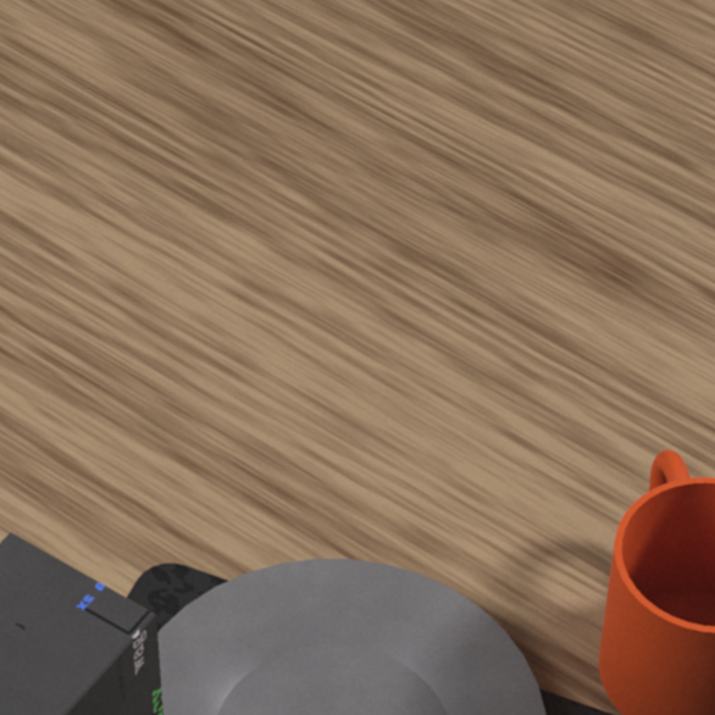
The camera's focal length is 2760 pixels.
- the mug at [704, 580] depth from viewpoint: 119.7cm
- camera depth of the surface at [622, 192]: 137.6cm
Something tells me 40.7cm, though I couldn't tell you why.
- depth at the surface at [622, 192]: 137.6cm
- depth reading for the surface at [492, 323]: 131.6cm
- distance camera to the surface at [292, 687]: 116.8cm
